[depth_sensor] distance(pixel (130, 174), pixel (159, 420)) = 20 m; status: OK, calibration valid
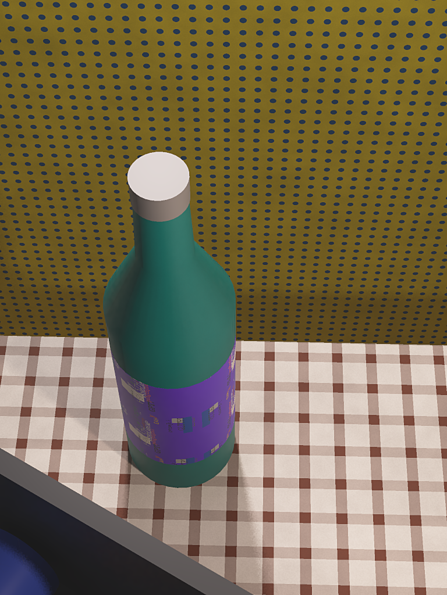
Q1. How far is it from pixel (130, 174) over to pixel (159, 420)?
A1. I think there's been a mix-up: it looks like 19.9 cm, not 20 m.

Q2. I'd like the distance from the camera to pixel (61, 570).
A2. around 70.6 cm

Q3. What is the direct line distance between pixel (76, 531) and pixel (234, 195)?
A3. around 60.7 cm

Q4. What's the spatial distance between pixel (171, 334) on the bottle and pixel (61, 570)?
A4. around 19.6 cm

